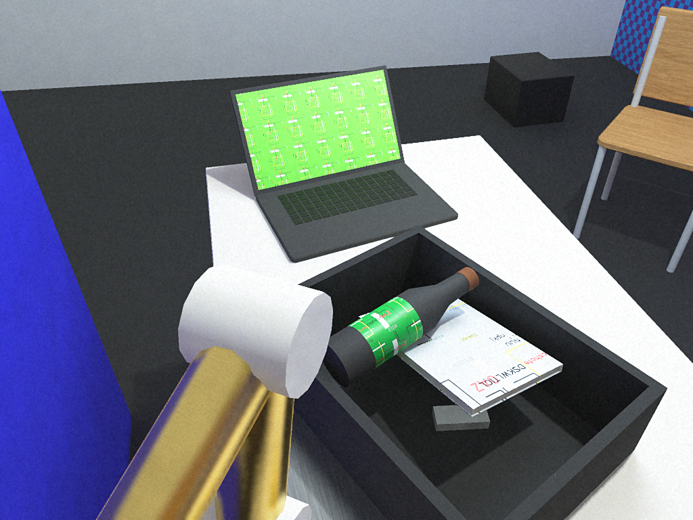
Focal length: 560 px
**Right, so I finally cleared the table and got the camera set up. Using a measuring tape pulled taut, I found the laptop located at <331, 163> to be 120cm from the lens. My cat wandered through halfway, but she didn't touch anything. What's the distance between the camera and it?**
120cm.

